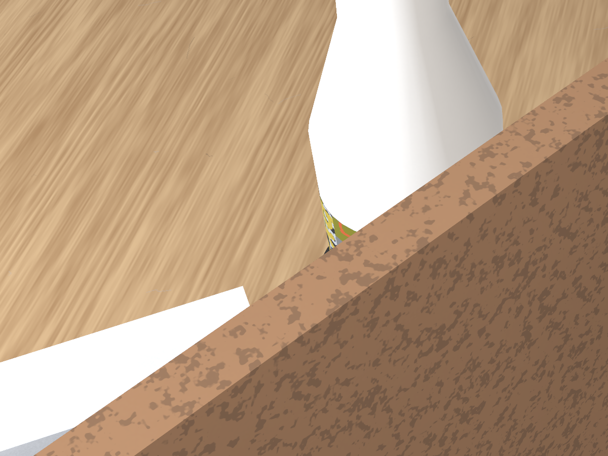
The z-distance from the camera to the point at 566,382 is 260 mm.
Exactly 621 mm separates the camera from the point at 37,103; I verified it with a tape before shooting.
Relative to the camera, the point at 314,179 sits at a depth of 544 mm.
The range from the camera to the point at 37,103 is 621 mm.
